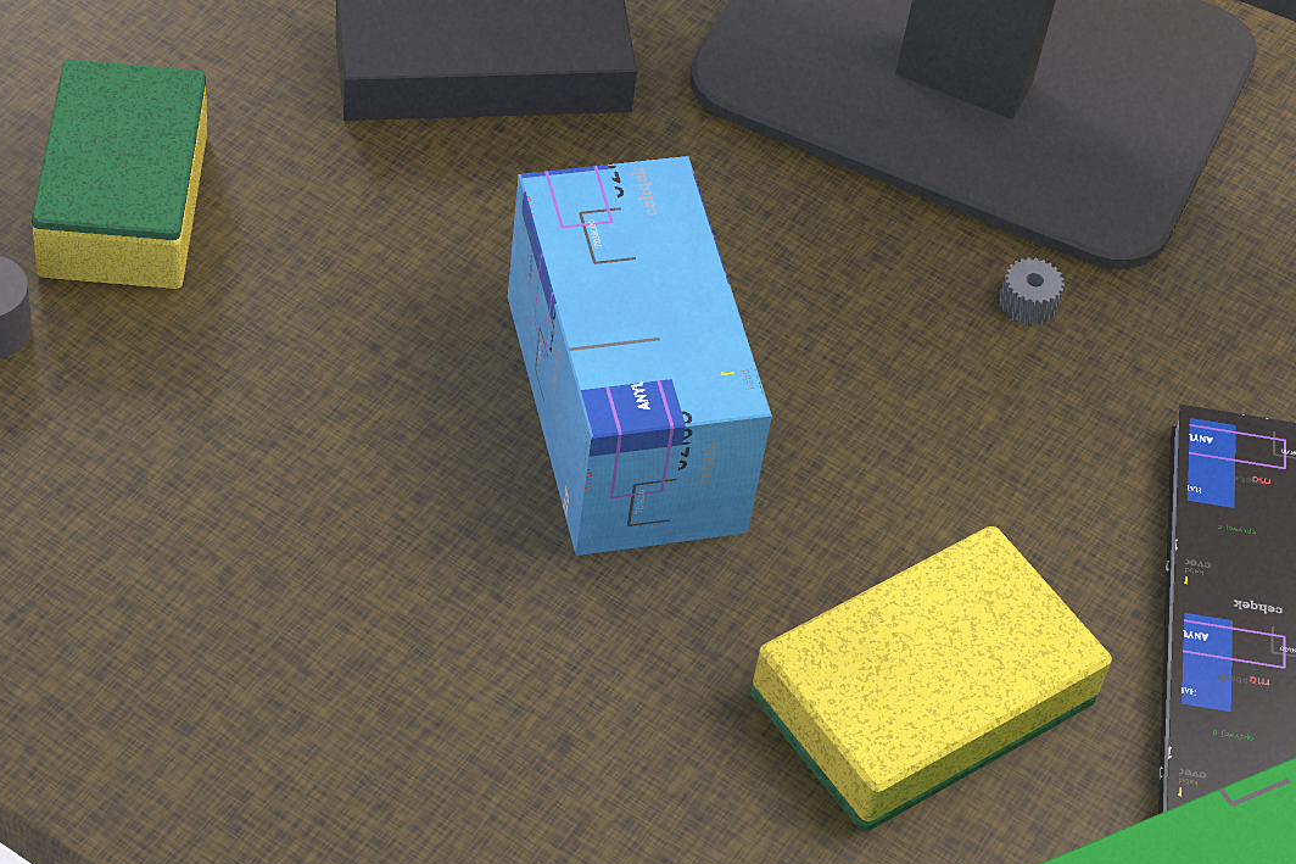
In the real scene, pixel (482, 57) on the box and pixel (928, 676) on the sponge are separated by 352 millimetres, point to point.
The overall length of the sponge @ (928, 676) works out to 116 millimetres.
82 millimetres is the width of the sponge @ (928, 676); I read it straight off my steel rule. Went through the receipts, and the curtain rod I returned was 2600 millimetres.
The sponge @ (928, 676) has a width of 82 millimetres.
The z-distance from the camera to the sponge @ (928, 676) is 1158 millimetres.
